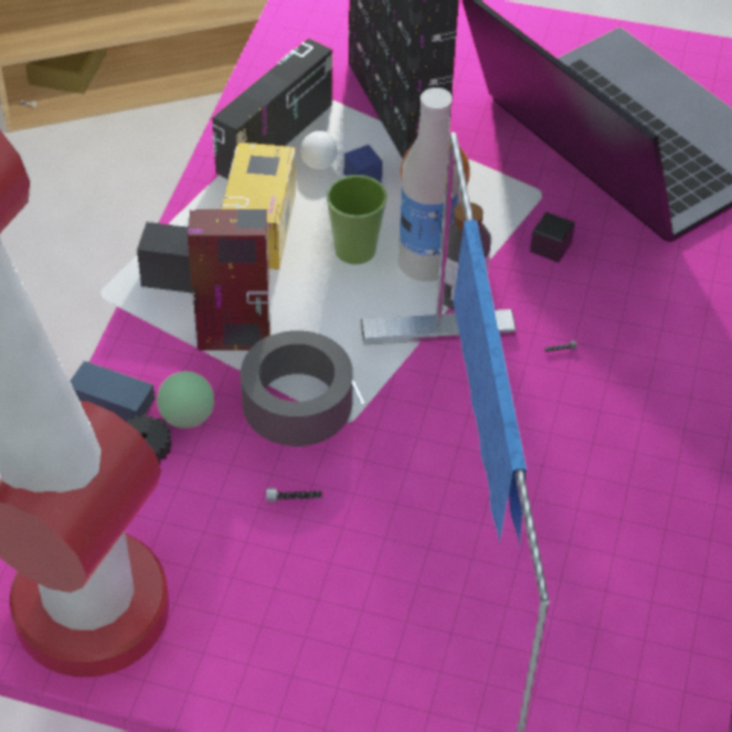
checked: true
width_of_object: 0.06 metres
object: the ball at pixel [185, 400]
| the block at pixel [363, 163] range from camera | 2.07 metres |
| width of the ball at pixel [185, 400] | 0.06 metres |
